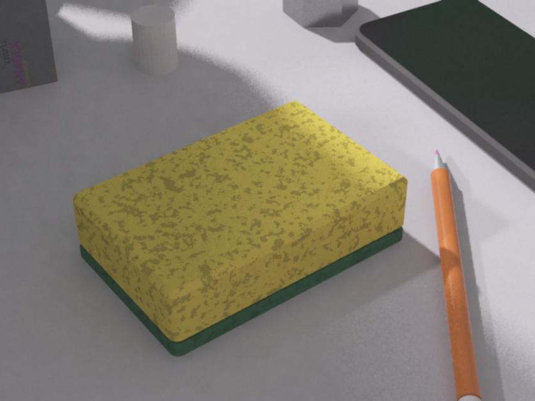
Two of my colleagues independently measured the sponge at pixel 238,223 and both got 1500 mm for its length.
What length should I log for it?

That 1500 mm doesn't fit this picture. I'd estimate 104 mm.

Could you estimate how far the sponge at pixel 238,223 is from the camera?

357 mm

